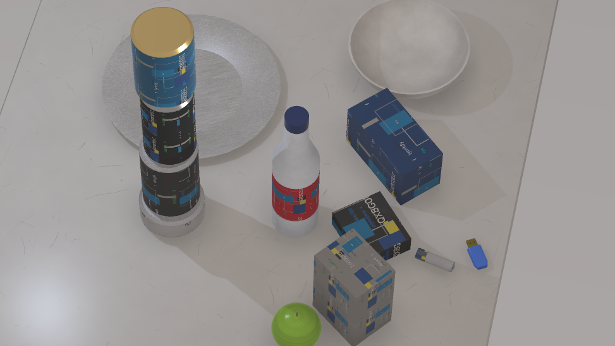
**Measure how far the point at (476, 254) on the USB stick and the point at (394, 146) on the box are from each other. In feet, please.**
~0.6 feet.

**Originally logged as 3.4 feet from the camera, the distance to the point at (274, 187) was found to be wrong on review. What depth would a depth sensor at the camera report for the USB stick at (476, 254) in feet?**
~9.7 feet.

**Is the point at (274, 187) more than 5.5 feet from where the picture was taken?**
Yes.

